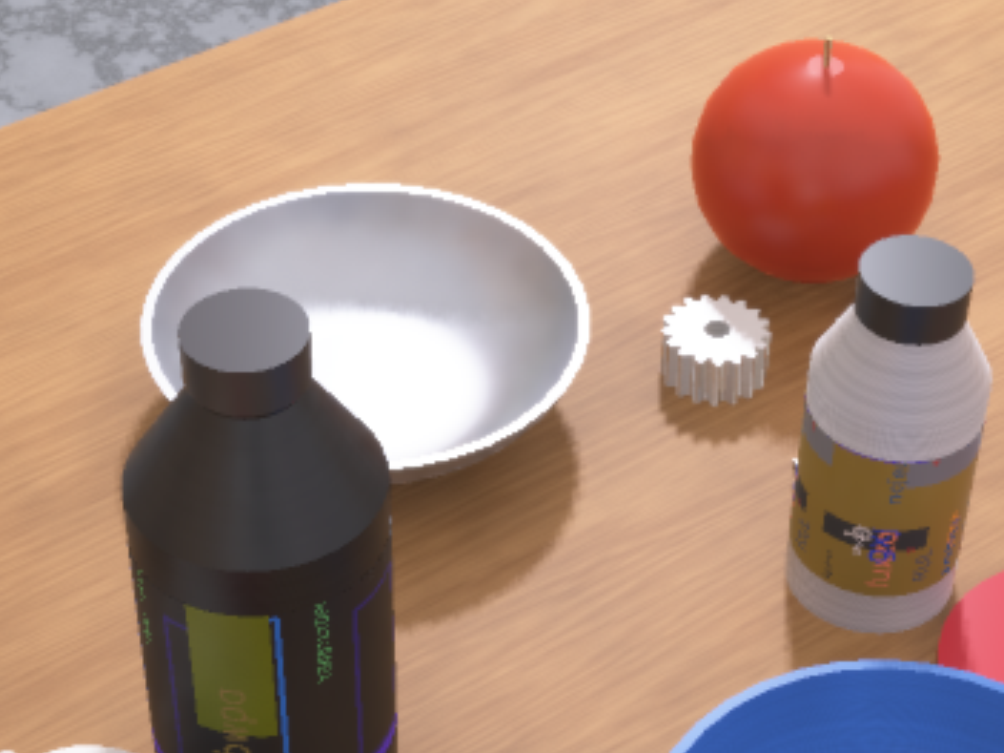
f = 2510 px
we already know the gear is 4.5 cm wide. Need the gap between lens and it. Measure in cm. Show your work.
Actual size ≈ 4.5 cm (your figure)
Opposite edges: (661, 344), (769, 356)
Size in the image = √((769 − 661)² + (356 − 344)²) = 109 px
Distance = focal length × actual size / size in the image = 2510 × 4.5 / 109 = 103.6 cm
